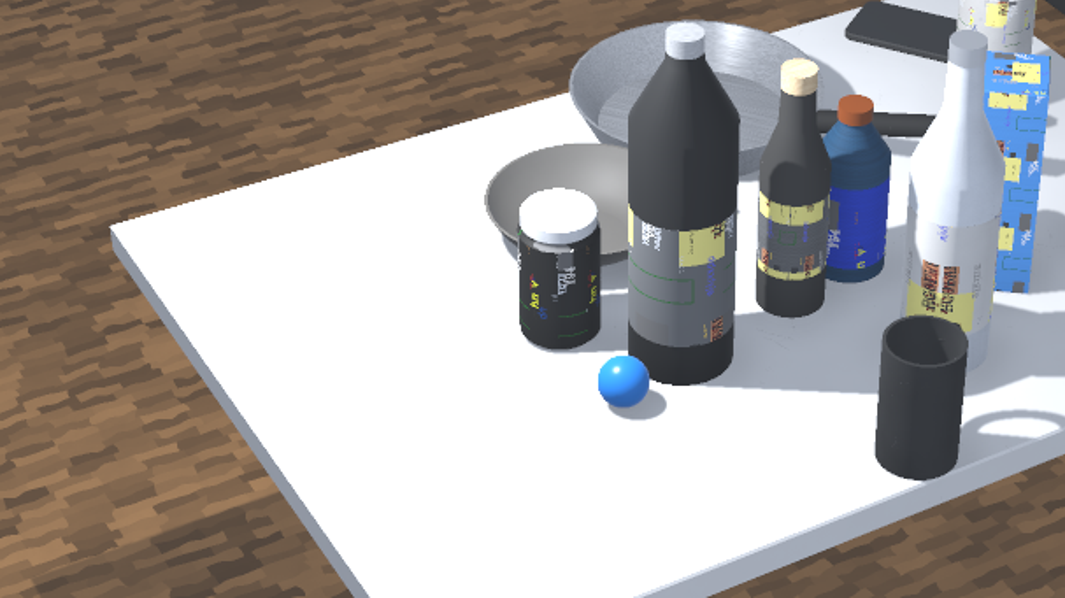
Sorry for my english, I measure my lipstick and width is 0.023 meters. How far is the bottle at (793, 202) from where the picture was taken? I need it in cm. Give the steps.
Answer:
Physical span ≈ 5.8 cm
Endpoints: (758, 186), (828, 189)
Span in pixels = √((828 − 758)² + (189 − 186)²) = 70 px
Focal length ≈ 2590 px
Depth = focal length × physical span ÷ span in pixels = 2590 × 5.8 ÷ 70 = 214.6 cm
